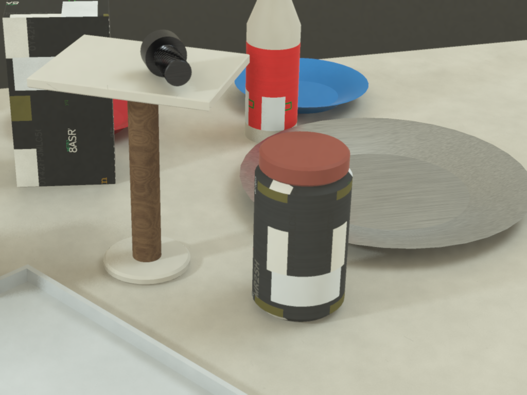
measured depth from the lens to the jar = 0.795 m
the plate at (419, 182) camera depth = 1.045 m
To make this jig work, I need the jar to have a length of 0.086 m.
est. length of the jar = 0.141 m
